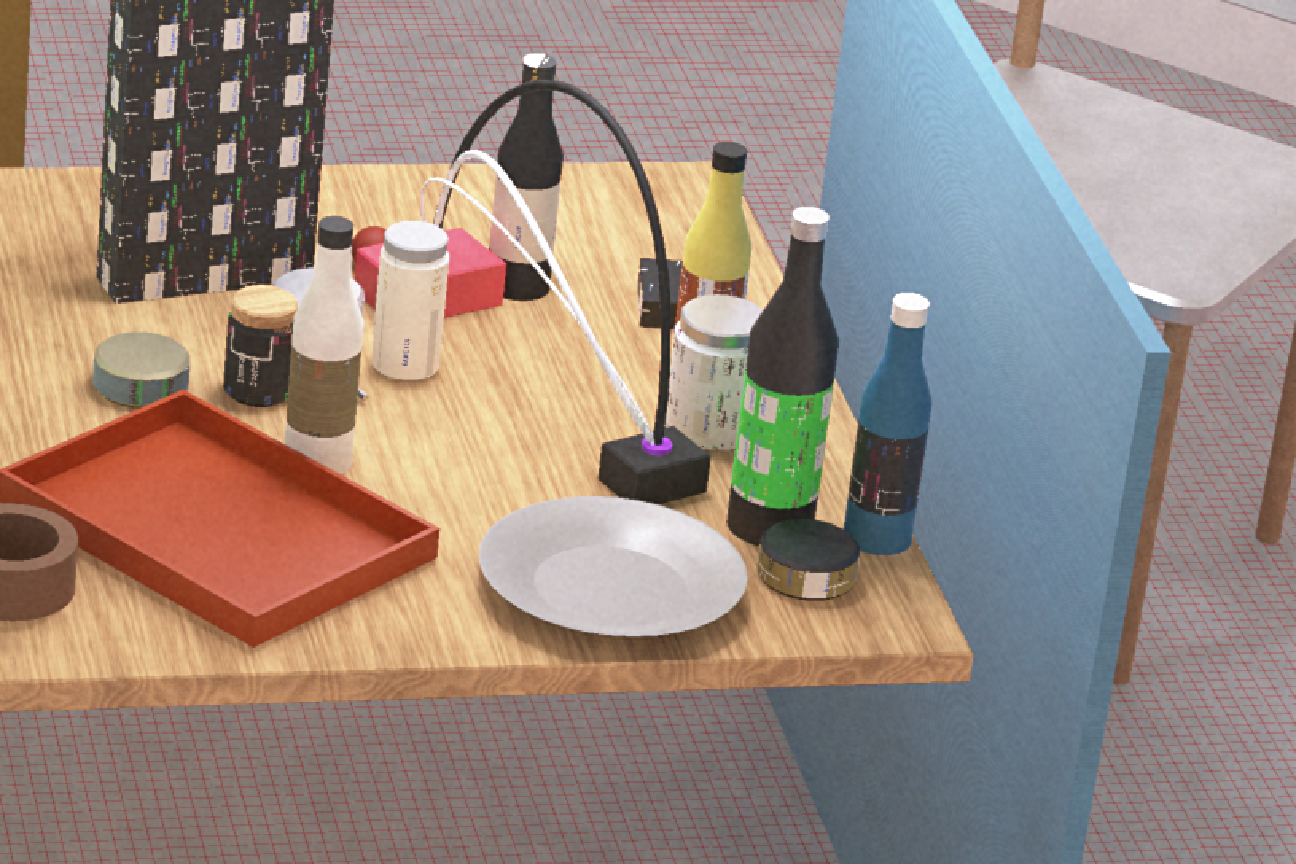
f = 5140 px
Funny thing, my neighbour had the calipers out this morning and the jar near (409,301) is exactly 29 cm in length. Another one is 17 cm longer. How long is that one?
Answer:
That comes to 46 cm.
